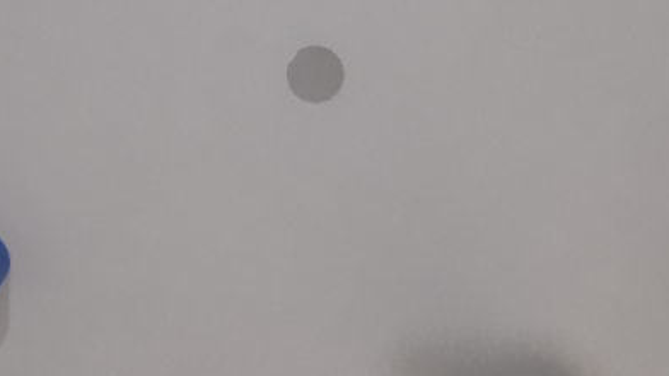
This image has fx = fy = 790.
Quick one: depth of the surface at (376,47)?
34.2 centimetres
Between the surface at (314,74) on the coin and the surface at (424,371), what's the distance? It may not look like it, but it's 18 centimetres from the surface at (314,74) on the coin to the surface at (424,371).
18 centimetres
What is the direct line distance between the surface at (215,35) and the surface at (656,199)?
23 centimetres
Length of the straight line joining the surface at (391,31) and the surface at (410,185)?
7.7 centimetres
